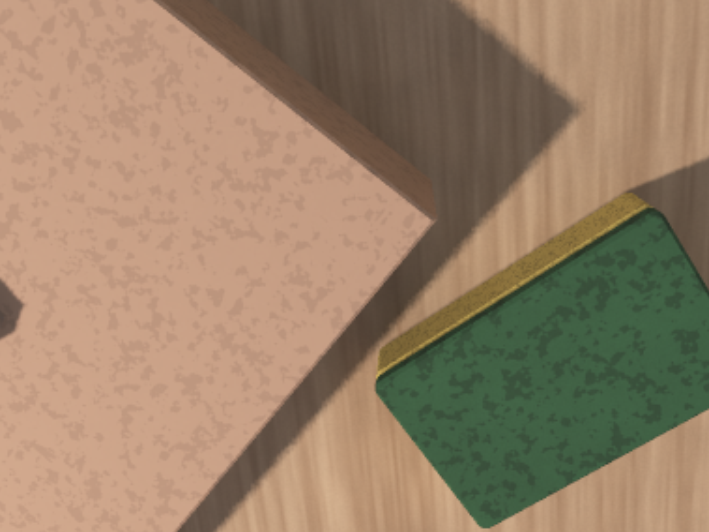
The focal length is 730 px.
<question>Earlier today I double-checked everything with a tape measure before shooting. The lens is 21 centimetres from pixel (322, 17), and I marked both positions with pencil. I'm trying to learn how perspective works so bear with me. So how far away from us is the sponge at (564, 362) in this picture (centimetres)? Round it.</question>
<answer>20 centimetres</answer>
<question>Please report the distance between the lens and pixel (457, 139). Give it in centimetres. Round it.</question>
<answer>22 centimetres</answer>
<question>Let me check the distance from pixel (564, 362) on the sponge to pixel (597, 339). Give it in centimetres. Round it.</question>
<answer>1 centimetre</answer>
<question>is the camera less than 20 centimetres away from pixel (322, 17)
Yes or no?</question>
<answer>no</answer>
